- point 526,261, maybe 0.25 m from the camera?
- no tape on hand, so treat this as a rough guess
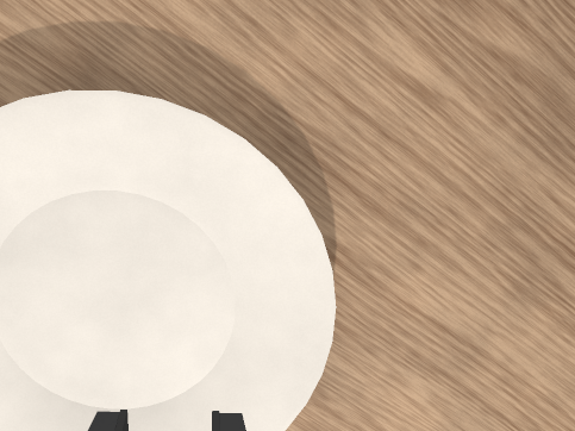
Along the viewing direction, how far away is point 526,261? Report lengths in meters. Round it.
around 0.26 m
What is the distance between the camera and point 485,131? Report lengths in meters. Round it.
around 0.24 m
